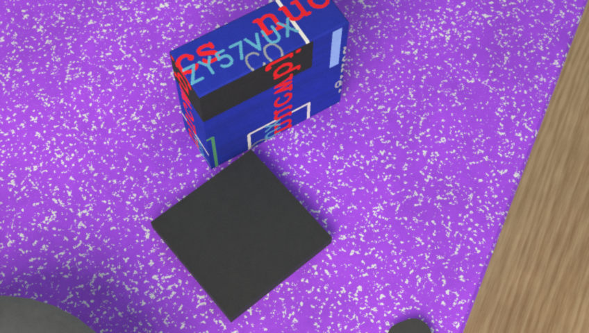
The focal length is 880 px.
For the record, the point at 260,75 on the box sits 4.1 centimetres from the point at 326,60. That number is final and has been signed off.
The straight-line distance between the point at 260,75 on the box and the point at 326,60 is 4.1 centimetres.
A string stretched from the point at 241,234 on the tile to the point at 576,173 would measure 81.5 centimetres.
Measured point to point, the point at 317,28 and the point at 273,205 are 9.4 centimetres apart.
